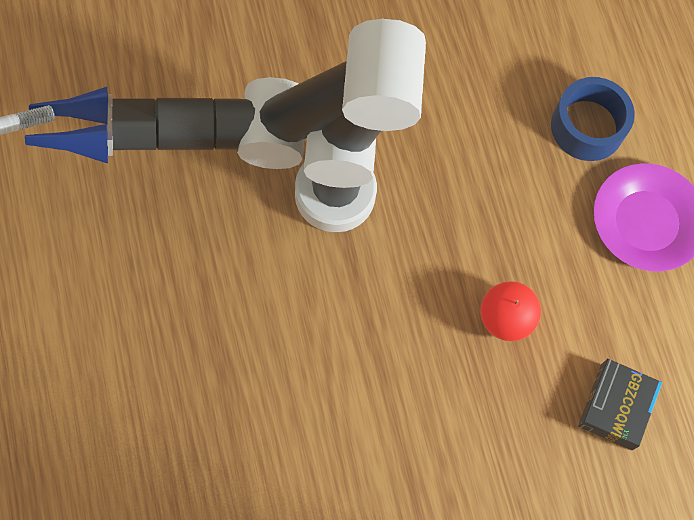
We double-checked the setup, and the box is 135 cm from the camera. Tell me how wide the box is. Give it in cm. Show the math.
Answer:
Depth = 135.0 cm (as stated)
Edges: (590, 393), (650, 416)
Size in the image = sqrt((650 - 590)^2 + (416 - 393)^2) = 64 px
Focal length: about 1150 px
True size = depth * size in the image / focal length = 135.0 * 64 / 1150 = 7.5 cm
